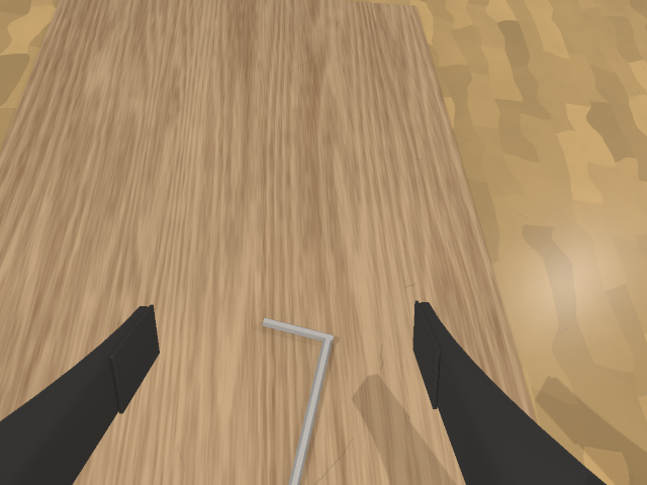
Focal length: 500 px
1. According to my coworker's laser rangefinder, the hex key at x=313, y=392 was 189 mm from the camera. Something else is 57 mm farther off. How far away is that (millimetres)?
246 mm
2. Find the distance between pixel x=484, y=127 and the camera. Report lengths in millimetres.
roughly 290 mm
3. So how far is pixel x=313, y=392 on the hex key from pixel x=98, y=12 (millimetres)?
roughly 267 mm
